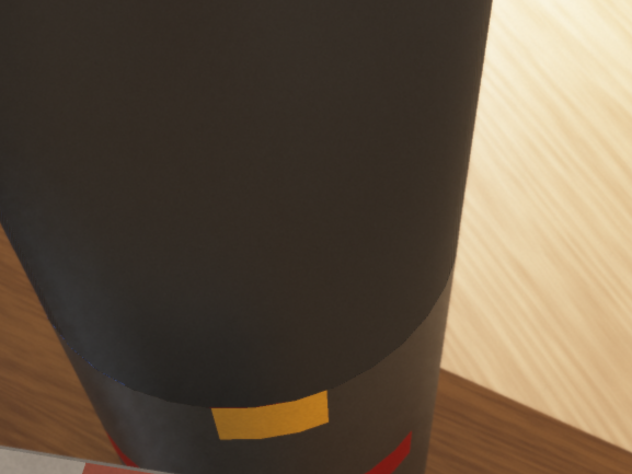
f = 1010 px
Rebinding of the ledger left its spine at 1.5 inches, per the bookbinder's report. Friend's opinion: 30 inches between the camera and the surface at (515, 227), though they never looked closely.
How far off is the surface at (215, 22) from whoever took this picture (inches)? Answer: Roughly 4.5 inches
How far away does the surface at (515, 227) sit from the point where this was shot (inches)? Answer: Roughly 39.1 inches
